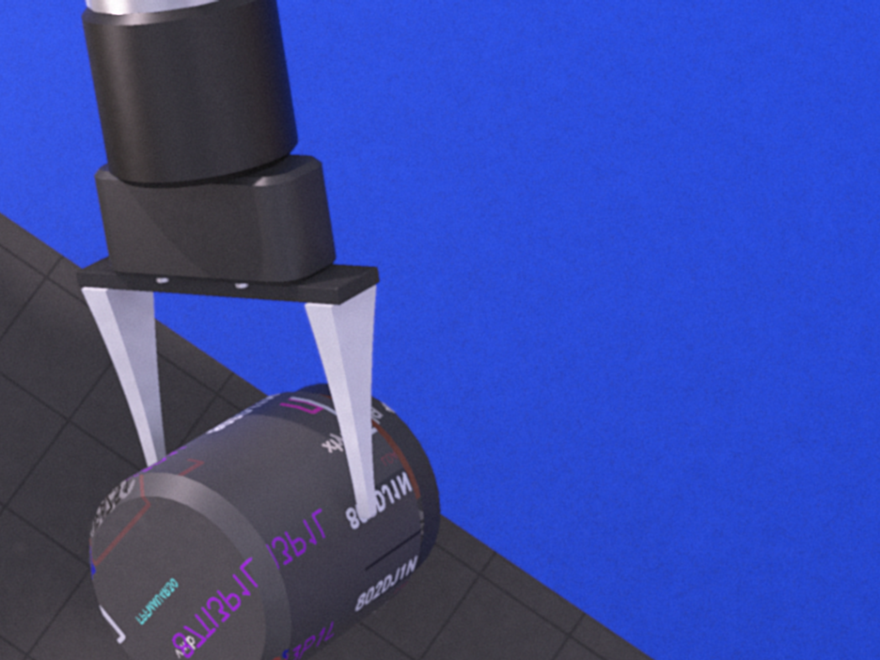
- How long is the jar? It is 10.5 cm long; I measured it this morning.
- 10.5 cm
